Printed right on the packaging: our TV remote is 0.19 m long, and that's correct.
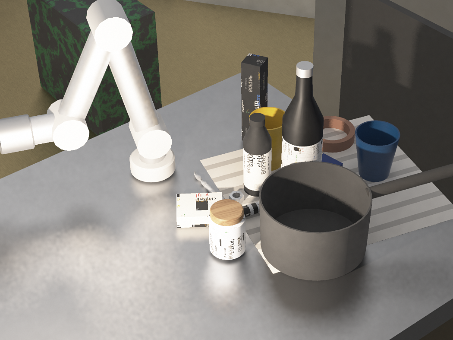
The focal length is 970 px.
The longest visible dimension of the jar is 0.11 m.
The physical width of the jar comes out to 0.06 m.
